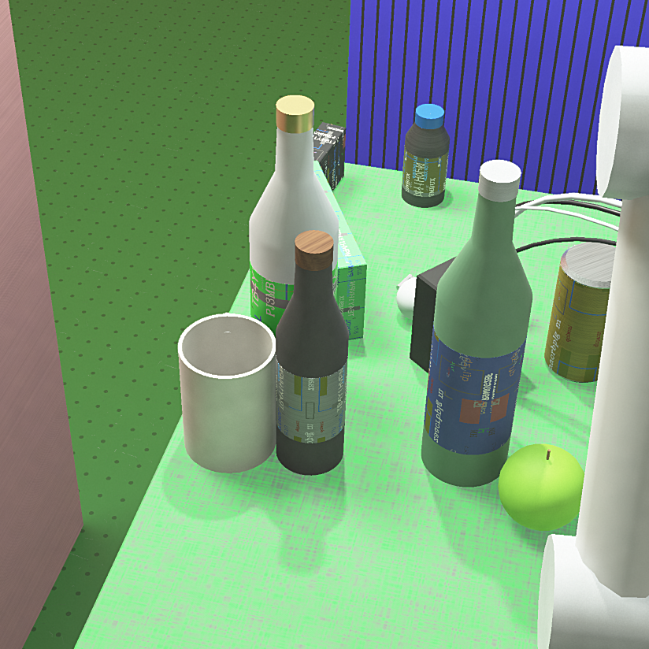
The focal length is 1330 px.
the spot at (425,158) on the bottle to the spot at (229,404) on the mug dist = 443 millimeters
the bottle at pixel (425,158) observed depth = 1424 millimeters
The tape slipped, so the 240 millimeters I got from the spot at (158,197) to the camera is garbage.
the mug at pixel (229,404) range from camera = 1103 millimeters
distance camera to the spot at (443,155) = 1428 millimeters
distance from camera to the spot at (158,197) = 2776 millimeters
